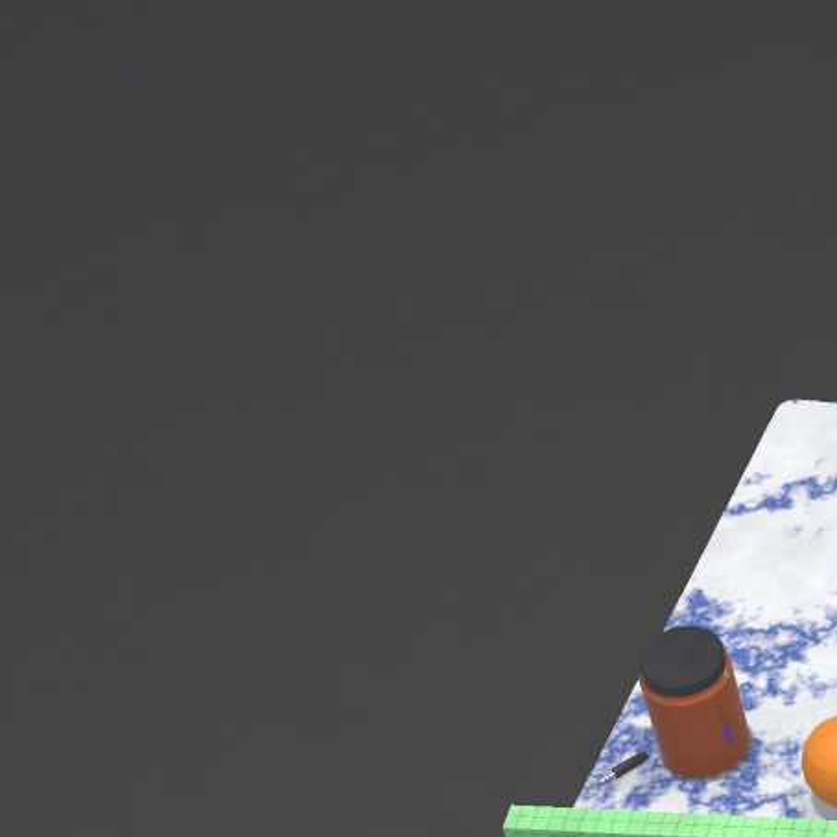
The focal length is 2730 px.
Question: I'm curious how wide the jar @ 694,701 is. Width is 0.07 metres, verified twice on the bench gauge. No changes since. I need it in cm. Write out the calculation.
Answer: Actual size ≈ 7.0 cm (given)
So the width is 7.0 cm.
